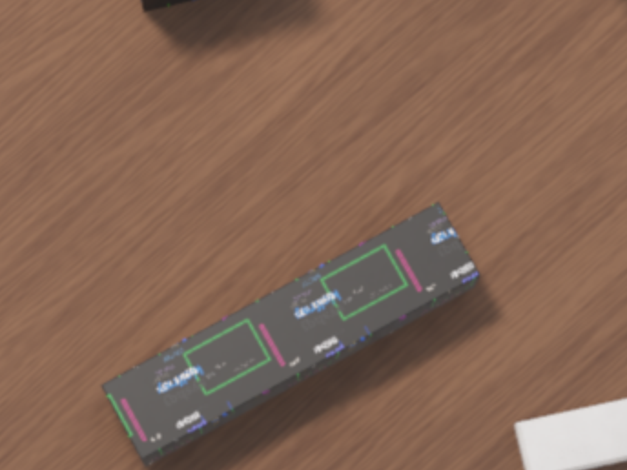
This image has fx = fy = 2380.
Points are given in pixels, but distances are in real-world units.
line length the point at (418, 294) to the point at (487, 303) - 56 mm
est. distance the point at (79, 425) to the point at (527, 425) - 229 mm
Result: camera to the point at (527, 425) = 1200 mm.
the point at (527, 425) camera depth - 1200 mm
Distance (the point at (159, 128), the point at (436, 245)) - 161 mm
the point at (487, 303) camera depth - 1223 mm
